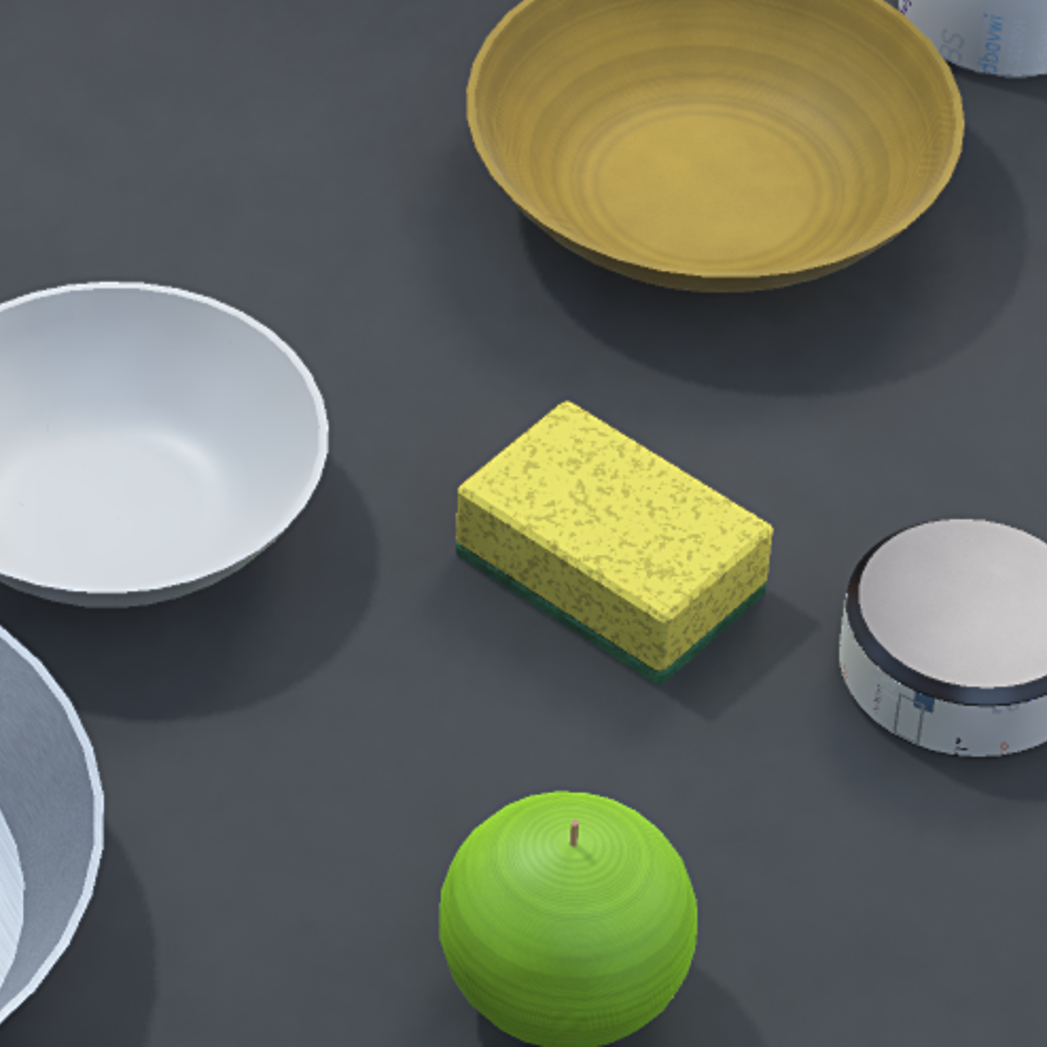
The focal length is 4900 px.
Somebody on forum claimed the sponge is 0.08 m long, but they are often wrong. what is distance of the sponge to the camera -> 1.68 m
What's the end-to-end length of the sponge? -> 0.1 m
